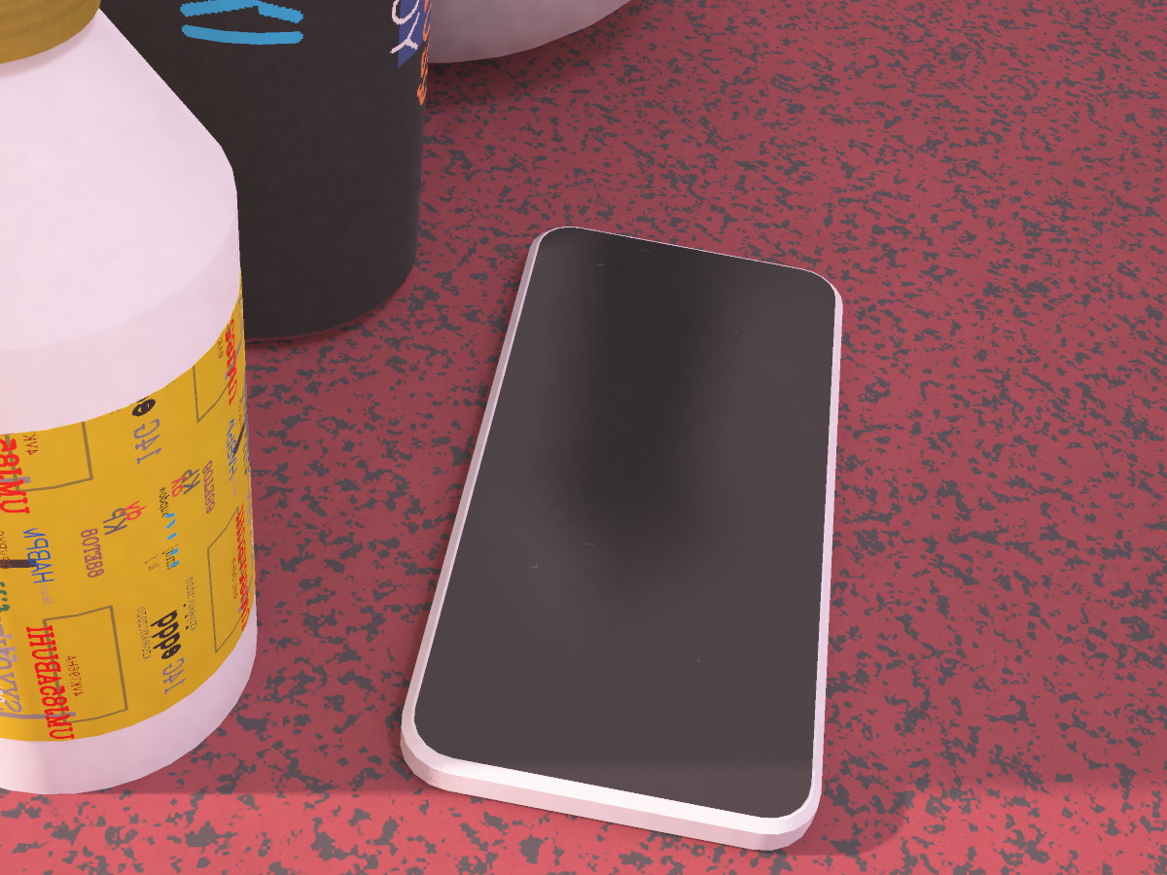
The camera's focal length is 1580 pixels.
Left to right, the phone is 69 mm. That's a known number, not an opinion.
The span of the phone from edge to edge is 69 mm.
